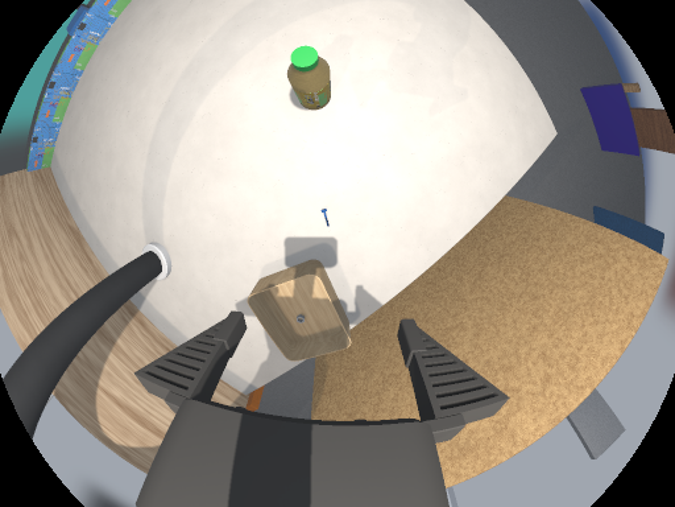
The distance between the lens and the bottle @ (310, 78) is 20.3 centimeters.
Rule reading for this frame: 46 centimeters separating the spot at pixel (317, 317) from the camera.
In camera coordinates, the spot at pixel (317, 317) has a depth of 46 centimeters.
